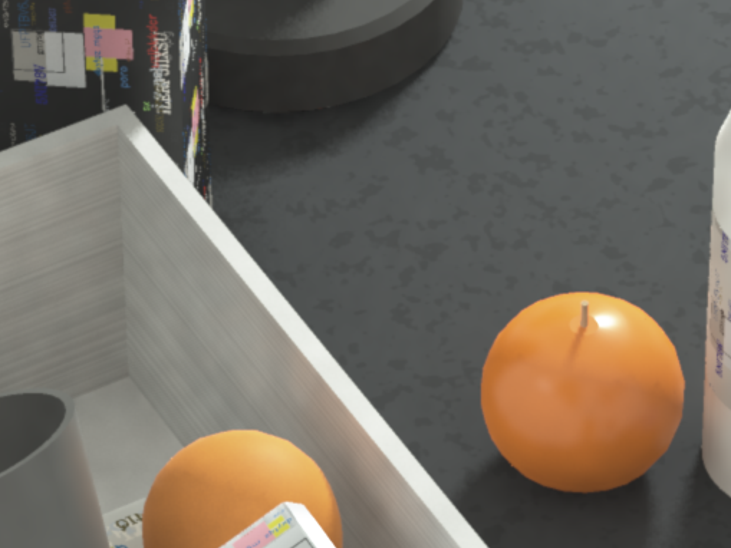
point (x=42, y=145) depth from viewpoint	2.03 m
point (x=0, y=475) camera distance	1.86 m
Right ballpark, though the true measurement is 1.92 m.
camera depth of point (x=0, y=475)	1.92 m
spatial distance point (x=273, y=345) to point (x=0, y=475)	0.16 m
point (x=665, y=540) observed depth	2.14 m
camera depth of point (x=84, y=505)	1.95 m
